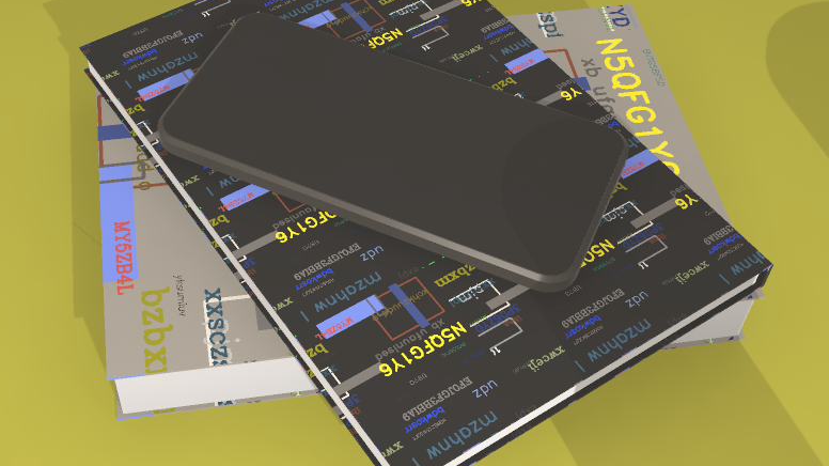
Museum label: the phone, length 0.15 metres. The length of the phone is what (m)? 0.15 metres.
